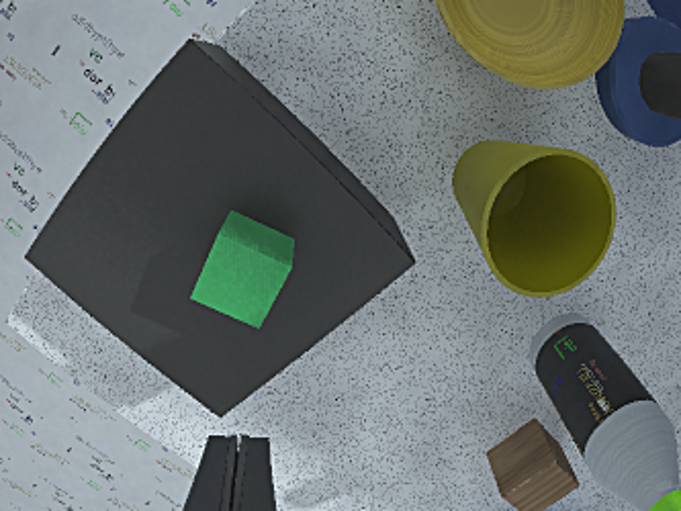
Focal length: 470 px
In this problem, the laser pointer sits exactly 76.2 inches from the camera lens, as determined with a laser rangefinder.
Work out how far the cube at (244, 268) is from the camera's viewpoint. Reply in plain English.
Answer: Roughly 7.8 inches.
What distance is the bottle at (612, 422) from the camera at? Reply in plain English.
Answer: I'd say 9.5 inches.
